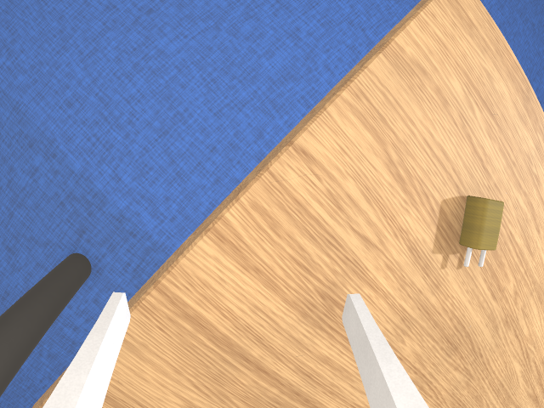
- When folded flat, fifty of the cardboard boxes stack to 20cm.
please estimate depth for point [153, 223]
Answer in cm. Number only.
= 94.2
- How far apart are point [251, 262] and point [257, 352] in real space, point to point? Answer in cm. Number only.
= 6.4
